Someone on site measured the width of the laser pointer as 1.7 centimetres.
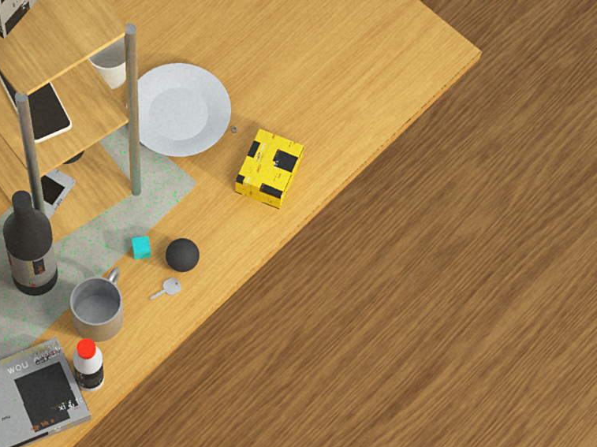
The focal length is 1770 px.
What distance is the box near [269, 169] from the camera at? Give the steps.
Actual span ≈ 8.5 cm
Endpoints: (246, 158), (292, 179)
Span in the image = sqrt((292 - 246)^2 + (179 - 158)^2) = 51 px
Distance from the camera = focal length * actual span / span in the image = 1770 * 8.5 / 51 = 295.0 cm
